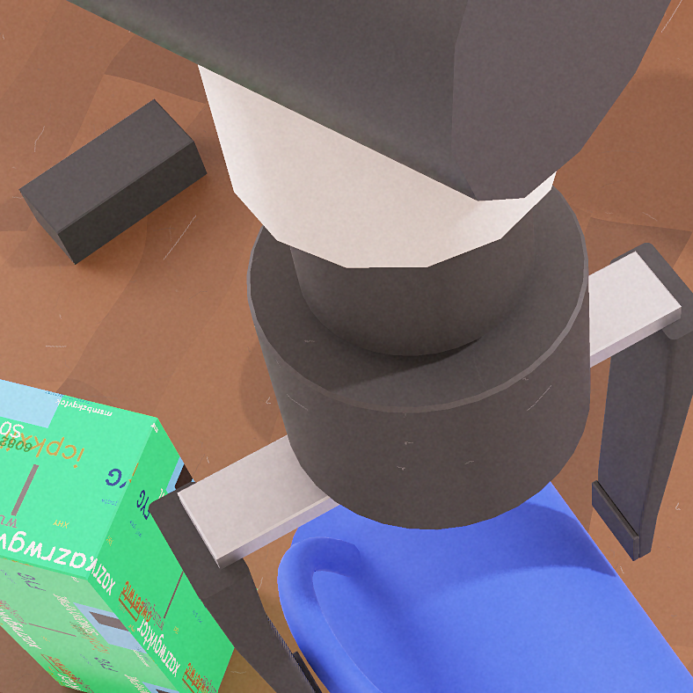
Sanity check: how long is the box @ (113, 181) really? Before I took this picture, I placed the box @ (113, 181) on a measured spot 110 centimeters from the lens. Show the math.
Depth ~ 110.0 cm (as stated)
Edge pixels: (44, 228), (185, 132)
Apparent size = sqrt((185 - 44)**2 + (228 - 132)**2) = 171 px
Focal length ~ 1740 px
True size = depth * apparent size / focal length = 110.0 * 171 / 1740 = 10.8 cm
